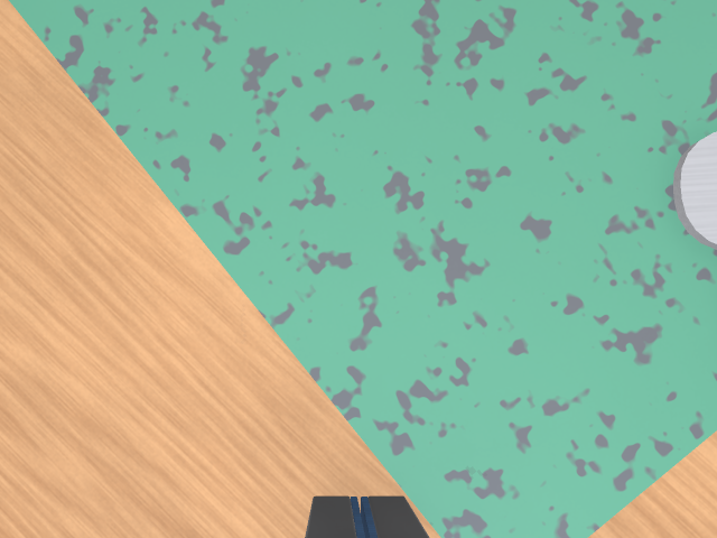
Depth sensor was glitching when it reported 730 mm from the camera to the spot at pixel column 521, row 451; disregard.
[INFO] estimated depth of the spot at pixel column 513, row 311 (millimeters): 146
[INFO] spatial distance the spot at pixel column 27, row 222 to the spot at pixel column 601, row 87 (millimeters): 128
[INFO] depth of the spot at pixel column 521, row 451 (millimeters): 144
